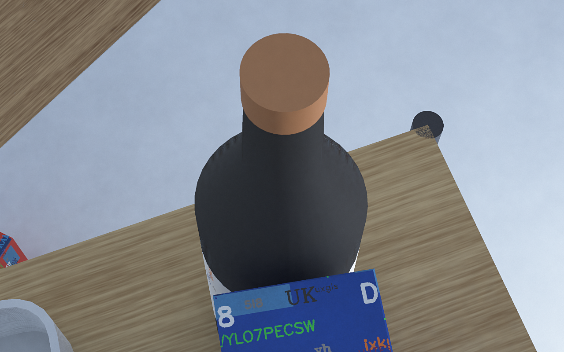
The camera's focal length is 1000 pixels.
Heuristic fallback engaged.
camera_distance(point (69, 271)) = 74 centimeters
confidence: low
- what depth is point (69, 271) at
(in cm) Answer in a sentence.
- It's about 61.6 centimeters away.
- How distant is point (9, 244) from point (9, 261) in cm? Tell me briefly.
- Straight line: 2.6 centimeters.
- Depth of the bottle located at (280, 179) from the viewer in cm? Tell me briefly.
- Roughly 37.4 centimeters.
